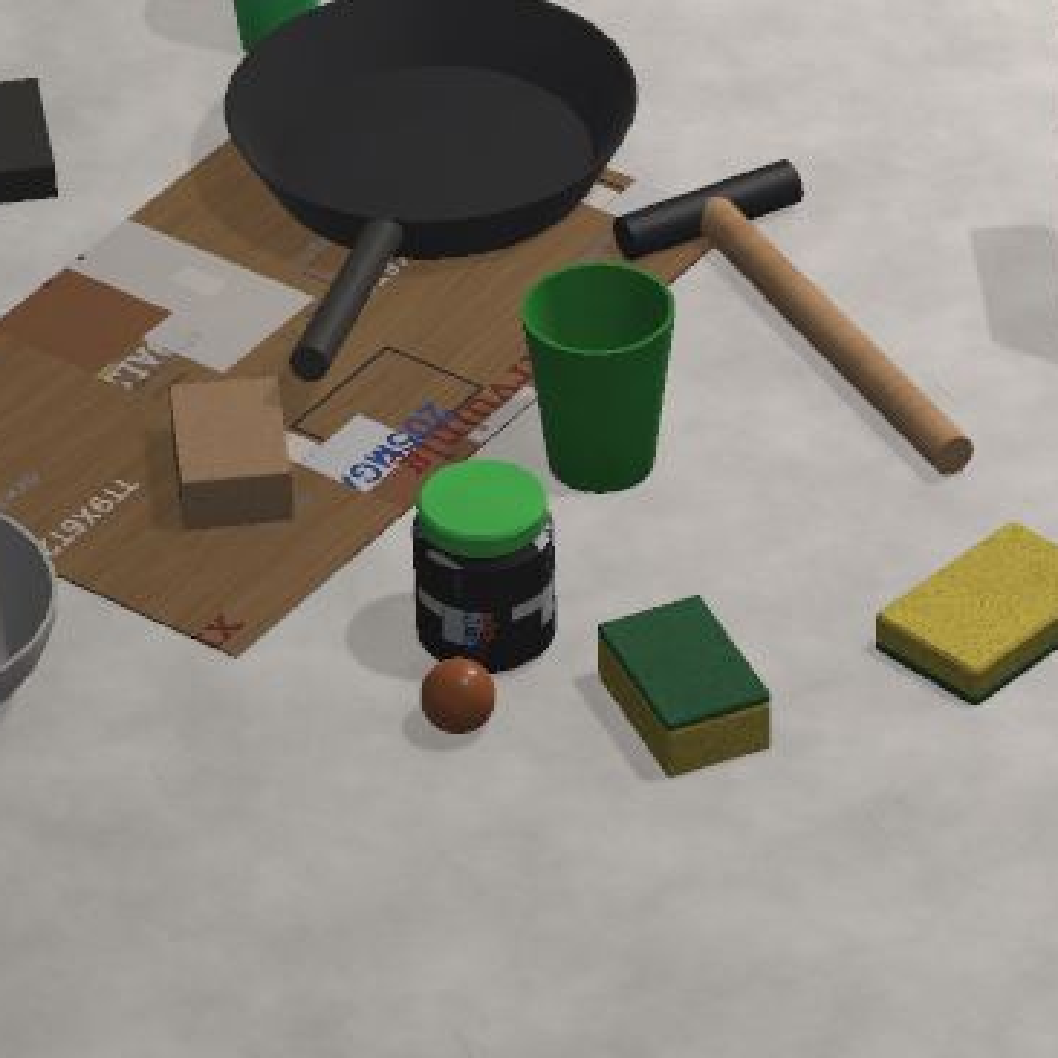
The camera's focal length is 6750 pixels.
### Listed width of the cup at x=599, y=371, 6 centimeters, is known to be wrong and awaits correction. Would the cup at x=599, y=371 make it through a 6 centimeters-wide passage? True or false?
false

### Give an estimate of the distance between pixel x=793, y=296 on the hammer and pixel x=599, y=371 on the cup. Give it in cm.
20

